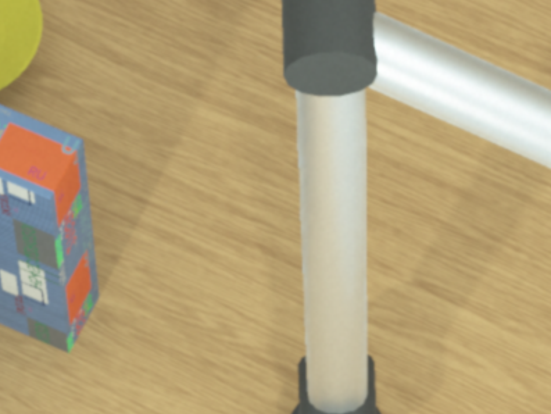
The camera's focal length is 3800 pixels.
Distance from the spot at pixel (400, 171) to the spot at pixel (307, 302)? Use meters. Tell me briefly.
Straight line: 0.4 m.
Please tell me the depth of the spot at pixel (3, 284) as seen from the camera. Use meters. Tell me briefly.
Estimated at 3.01 m.
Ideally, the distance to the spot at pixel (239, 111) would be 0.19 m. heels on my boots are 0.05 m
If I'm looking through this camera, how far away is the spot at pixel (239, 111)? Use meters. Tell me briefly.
Maybe 3.17 m.
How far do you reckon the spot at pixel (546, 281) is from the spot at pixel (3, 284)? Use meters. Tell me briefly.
Around 0.45 m.
